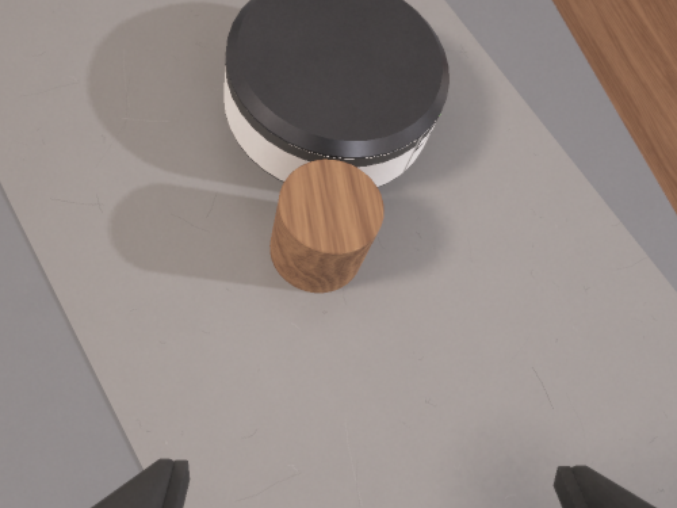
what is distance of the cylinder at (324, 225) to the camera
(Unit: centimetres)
22.1 cm
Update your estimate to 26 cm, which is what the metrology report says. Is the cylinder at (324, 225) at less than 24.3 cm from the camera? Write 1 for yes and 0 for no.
0
